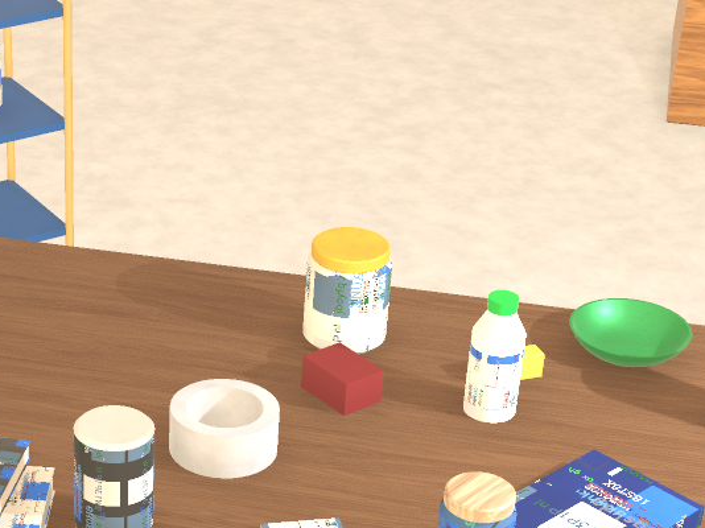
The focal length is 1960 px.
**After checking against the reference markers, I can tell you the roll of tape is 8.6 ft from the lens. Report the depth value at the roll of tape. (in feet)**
Depth: 8.6 ft.

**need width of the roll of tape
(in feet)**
0.5 ft

